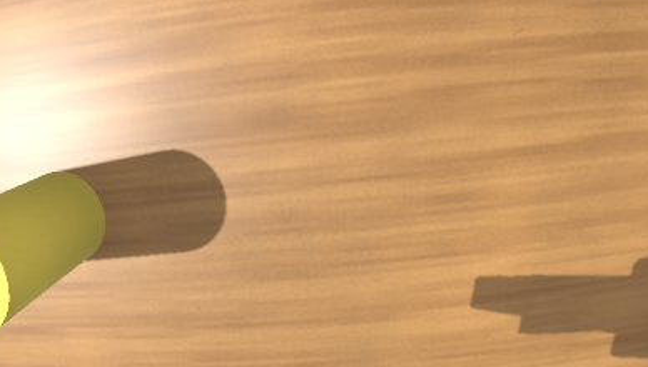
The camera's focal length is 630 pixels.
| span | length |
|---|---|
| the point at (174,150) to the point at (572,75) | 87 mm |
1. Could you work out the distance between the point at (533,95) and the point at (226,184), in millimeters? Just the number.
68
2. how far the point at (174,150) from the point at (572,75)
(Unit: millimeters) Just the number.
87
